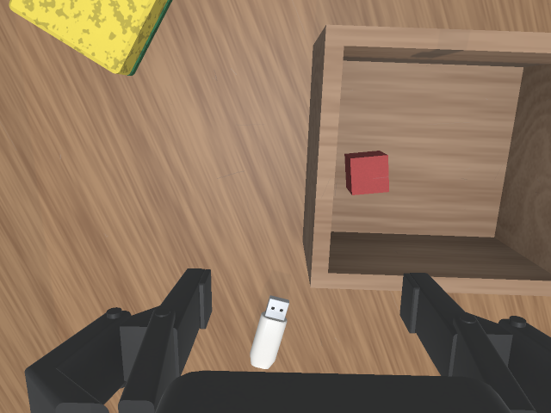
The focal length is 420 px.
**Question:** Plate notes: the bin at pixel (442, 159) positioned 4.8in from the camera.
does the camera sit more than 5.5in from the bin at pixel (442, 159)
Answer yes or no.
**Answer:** no

